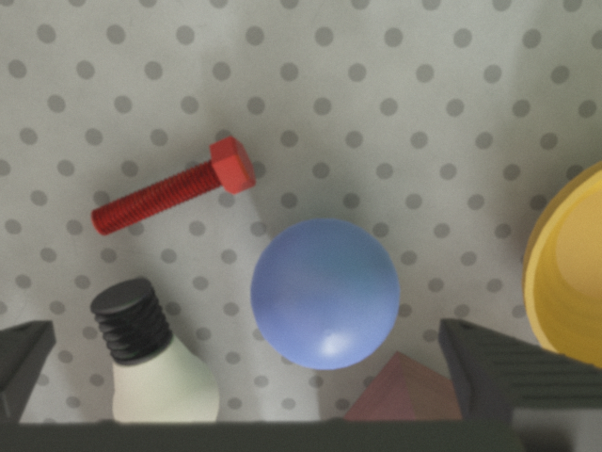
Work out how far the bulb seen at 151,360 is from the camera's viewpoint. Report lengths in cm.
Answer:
23 centimetres
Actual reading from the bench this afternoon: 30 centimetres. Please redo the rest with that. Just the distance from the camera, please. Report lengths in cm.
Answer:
30 centimetres
